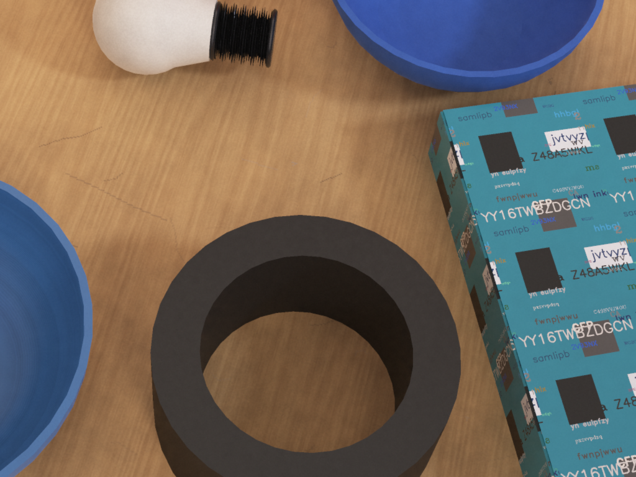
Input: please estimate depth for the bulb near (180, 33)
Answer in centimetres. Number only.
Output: 56.1
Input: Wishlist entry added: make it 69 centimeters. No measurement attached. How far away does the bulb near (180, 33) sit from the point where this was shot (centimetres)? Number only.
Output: 56.1
